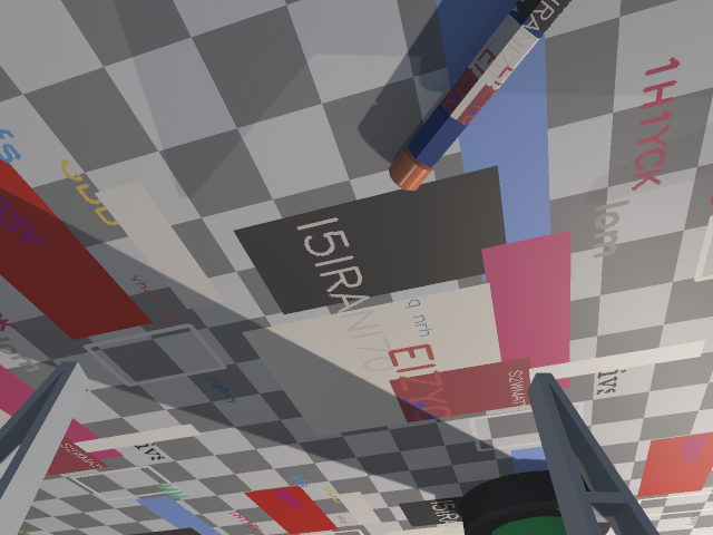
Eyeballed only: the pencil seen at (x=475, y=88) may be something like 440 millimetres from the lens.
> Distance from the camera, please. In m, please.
Maybe 0.117m.
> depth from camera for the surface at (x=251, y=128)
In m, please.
Approximately 0.135m.
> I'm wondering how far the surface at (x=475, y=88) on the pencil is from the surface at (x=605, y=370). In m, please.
~0.155m
